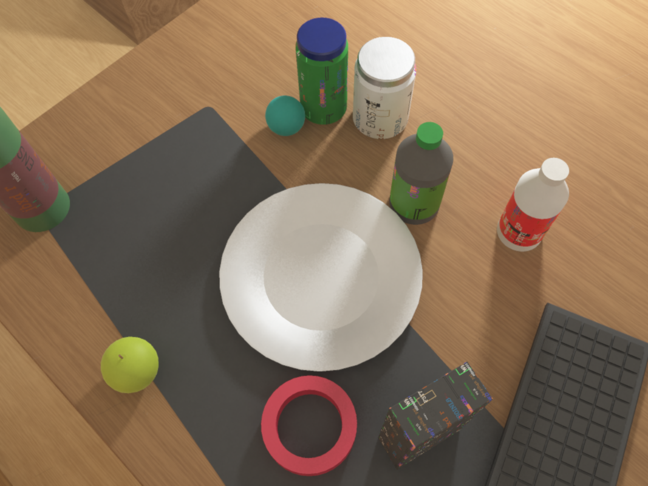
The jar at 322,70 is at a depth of 0.82 meters.
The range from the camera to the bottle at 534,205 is 0.74 meters.
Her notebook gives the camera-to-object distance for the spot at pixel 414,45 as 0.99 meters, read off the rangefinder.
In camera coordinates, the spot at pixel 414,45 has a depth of 0.99 meters.
